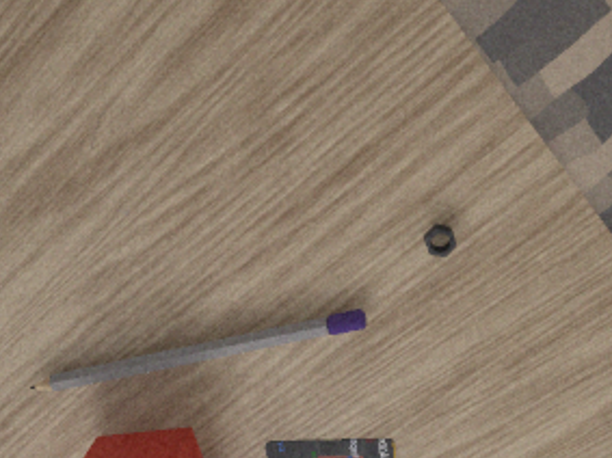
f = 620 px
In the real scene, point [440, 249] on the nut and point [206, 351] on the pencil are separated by 9.4 centimetres, point to point.
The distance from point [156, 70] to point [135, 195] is 4.3 centimetres.
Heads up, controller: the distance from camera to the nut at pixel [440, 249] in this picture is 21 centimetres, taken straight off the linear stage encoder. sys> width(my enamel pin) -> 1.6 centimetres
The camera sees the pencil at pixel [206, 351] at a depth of 23.4 centimetres.
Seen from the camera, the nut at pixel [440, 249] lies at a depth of 21 centimetres.
